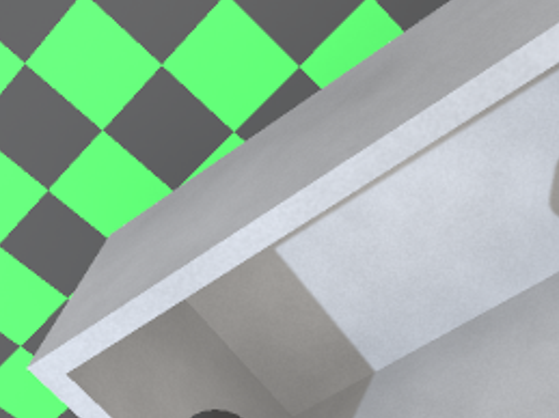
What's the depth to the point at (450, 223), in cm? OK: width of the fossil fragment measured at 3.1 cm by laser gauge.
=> 17.9 cm
